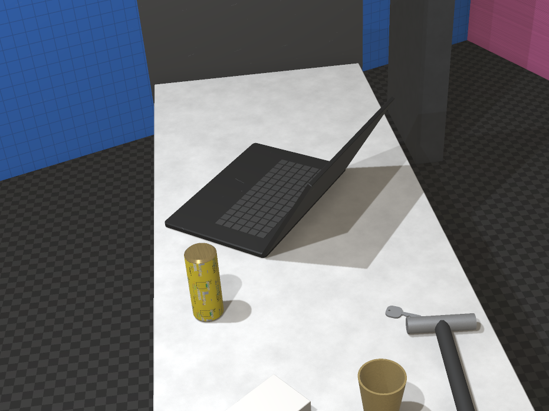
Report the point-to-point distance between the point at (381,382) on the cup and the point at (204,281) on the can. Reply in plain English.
Looks like 330 millimeters.
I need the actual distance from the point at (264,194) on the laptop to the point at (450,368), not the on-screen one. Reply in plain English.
Roughly 586 millimeters.
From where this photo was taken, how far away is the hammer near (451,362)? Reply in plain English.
Somewhere near 1194 millimeters.
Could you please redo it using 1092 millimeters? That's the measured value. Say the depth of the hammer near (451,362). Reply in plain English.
No need to estimate: it's 1092 millimeters.
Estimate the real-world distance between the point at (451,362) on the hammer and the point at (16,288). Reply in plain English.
1903 millimeters
